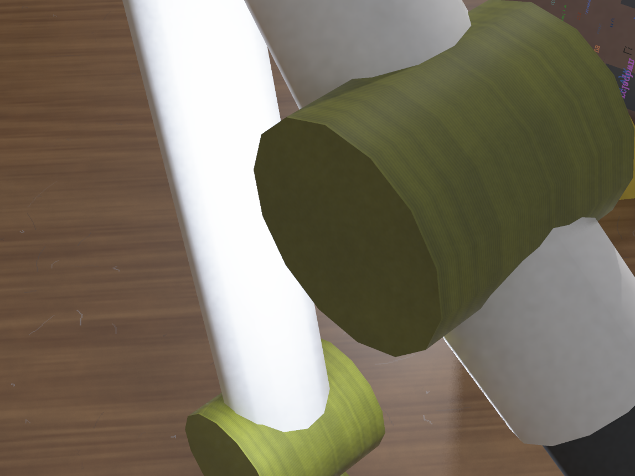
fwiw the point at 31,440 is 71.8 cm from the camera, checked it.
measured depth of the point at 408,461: 71.6 cm
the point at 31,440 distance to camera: 71.8 cm
